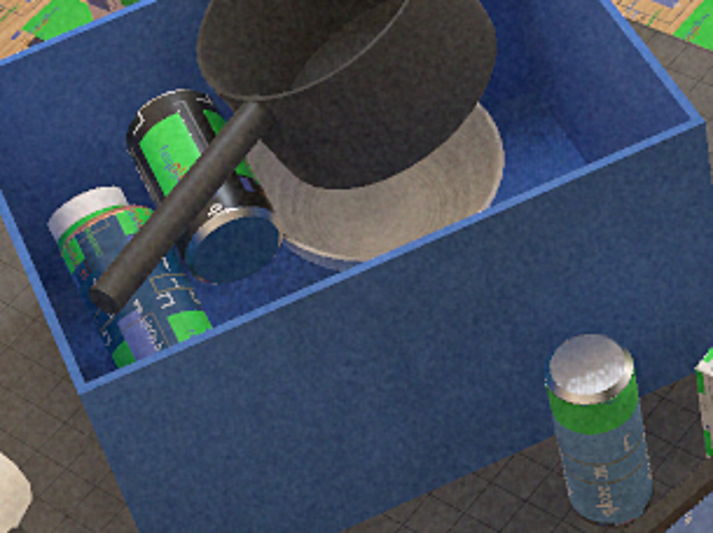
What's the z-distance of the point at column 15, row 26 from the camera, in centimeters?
322 centimetres

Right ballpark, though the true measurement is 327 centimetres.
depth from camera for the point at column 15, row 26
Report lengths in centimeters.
327 centimetres

